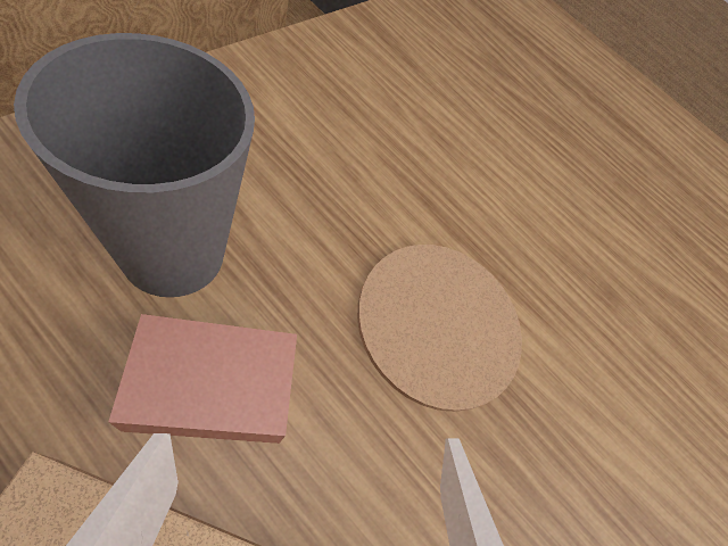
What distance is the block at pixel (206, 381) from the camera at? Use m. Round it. 0.18m
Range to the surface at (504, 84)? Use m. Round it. 0.37m
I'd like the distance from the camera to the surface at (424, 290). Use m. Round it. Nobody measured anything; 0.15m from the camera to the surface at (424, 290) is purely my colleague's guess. 0.25m
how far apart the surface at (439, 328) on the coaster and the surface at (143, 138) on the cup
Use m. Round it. 0.17m
